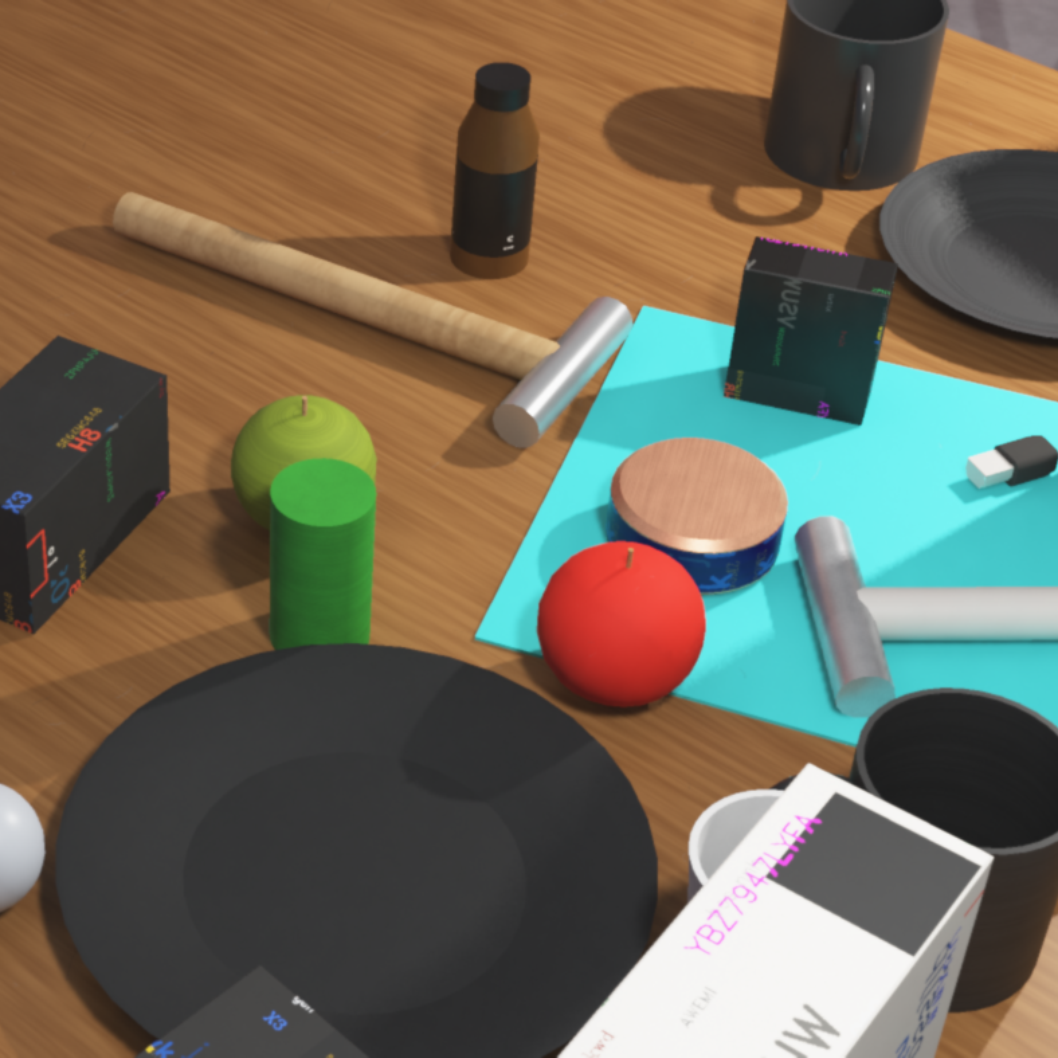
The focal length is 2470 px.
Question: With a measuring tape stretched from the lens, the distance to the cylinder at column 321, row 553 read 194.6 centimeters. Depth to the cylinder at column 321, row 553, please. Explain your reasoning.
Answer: Distance ≈ 194.6 cm (given)
There's nothing to calculate: the depth is 194.6 cm.
